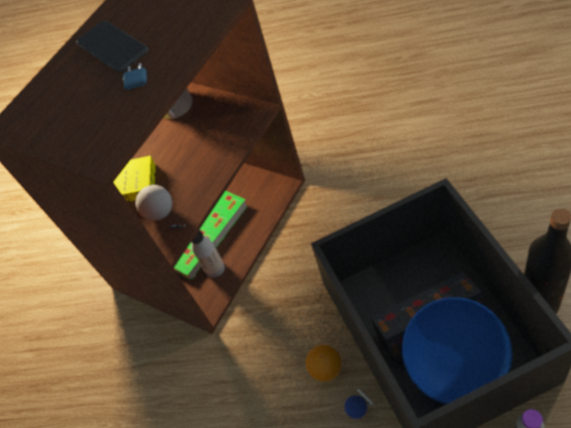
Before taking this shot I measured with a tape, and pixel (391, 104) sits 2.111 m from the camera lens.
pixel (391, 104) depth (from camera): 2.111 m
